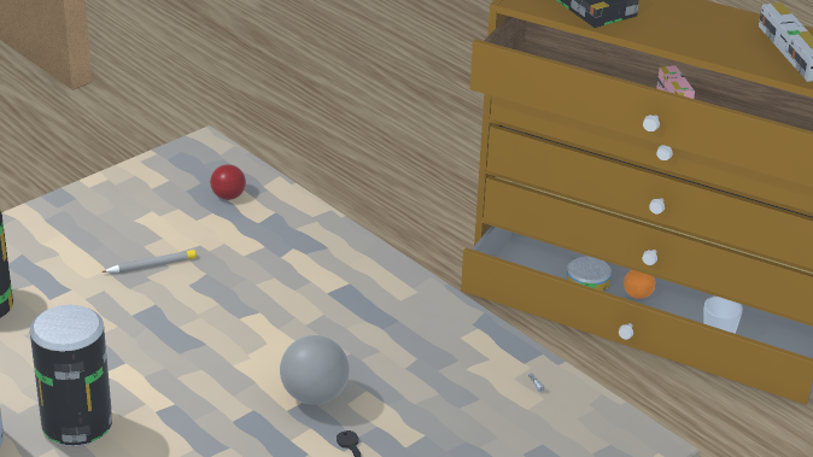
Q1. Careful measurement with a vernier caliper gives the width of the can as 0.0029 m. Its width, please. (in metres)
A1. That 0.0029 m doesn't fit this picture. I'd estimate 0.06 m.

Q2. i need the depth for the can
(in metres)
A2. roughly 1.6 m

